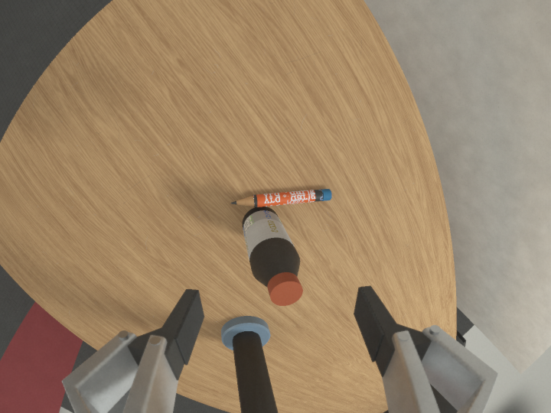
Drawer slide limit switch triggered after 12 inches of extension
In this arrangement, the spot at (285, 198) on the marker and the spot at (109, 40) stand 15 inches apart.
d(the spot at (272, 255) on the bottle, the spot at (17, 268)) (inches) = 24
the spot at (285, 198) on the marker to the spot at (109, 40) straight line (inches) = 15
